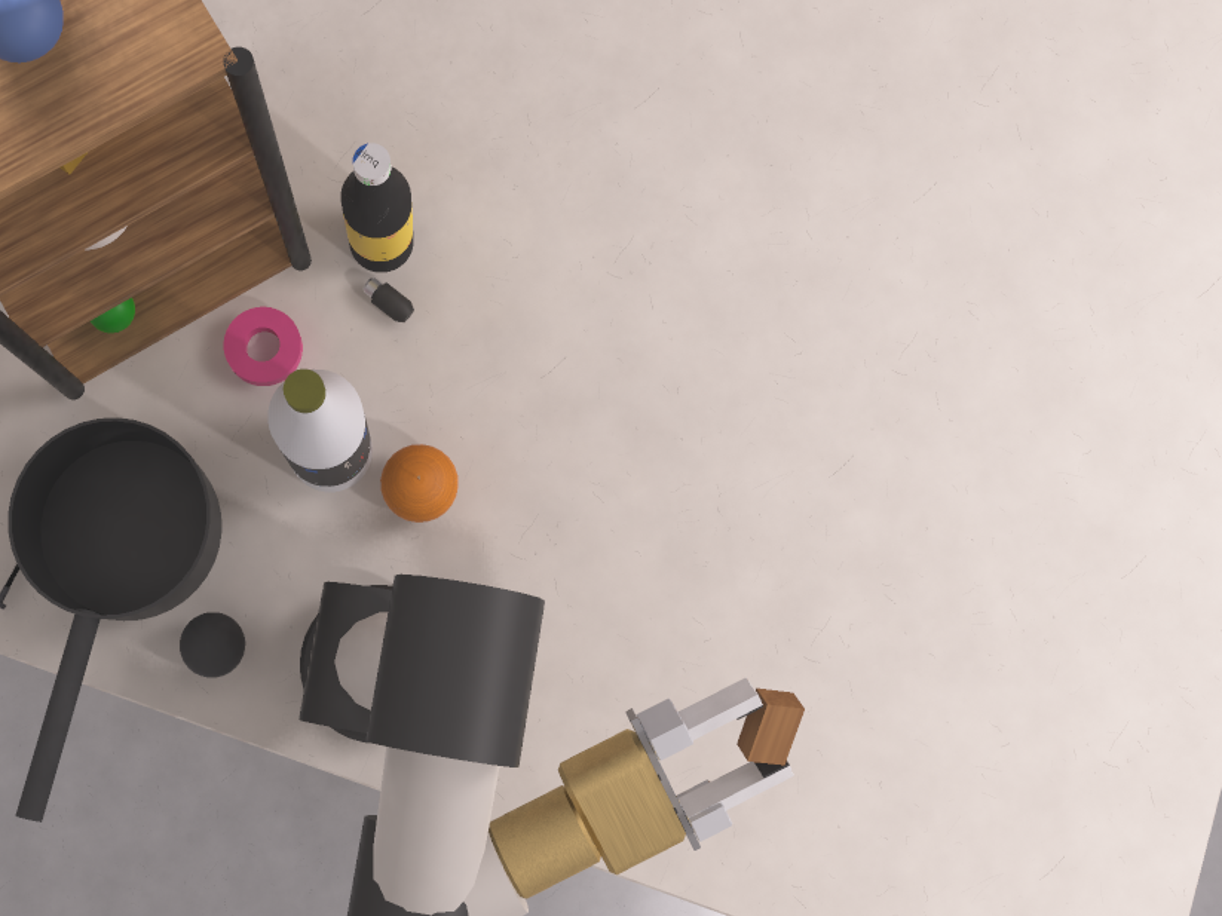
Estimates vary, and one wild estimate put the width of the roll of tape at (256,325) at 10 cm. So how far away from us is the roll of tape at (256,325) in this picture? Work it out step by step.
Actual size: about 7.0 cm
Endpoints: (224, 346), (302, 346)
Size in the image = 302 - 224 = 78 px
Focal length: about 1620 px
Distance from the camera = focal length * actual size / size in the image = 1620 * 7.0 / 78 = 145.4 cm
